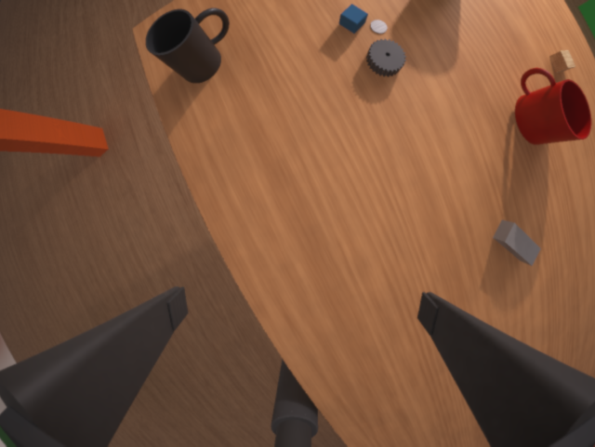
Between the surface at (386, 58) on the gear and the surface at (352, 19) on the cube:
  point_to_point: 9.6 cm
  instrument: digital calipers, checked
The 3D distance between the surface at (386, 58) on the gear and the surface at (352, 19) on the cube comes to 9.6 cm.
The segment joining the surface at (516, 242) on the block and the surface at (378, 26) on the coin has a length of 50.6 cm.
